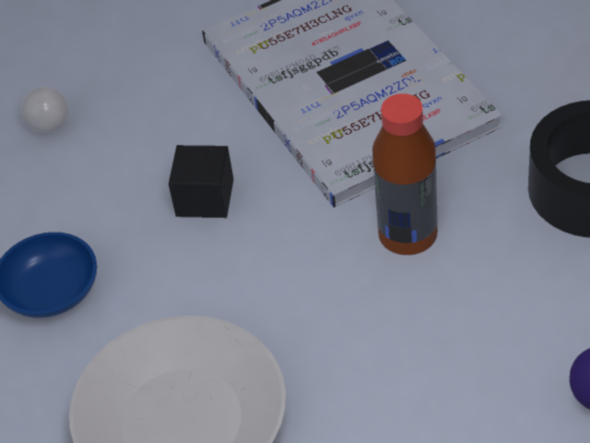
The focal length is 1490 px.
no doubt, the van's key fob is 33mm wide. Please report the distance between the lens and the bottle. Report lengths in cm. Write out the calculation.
Physical span ≈ 4.6 cm
Opposite edges: (374, 175), (436, 173)
Apparent span = √((436 − 374)² + (175 − 173)²) = 62 px
Depth = focal length × physical span / apparent span = 1490 × 4.6 / 62 = 110.5 cm
